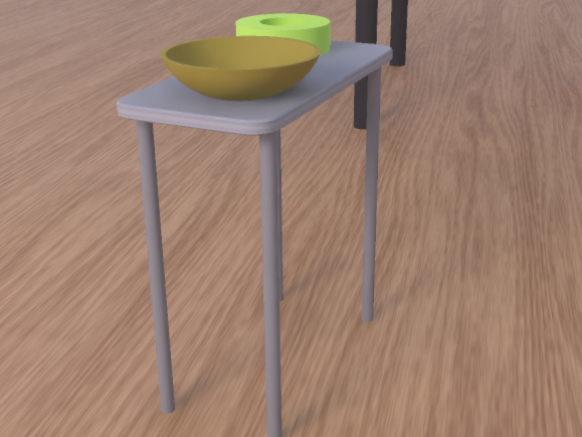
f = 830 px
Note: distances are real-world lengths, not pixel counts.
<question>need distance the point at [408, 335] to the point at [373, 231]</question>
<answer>85 millimeters</answer>
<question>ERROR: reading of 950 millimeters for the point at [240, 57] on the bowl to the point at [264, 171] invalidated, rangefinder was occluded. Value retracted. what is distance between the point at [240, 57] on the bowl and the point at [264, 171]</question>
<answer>92 millimeters</answer>
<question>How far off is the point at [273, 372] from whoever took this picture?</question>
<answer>490 millimeters</answer>
